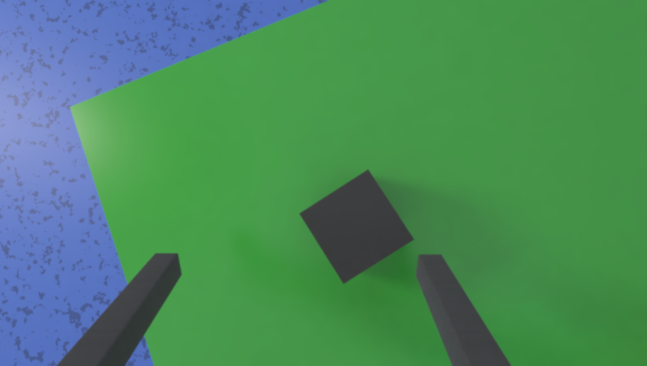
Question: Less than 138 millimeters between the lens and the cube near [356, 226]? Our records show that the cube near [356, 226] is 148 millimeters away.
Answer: no

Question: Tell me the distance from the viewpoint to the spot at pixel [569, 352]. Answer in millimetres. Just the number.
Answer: 173

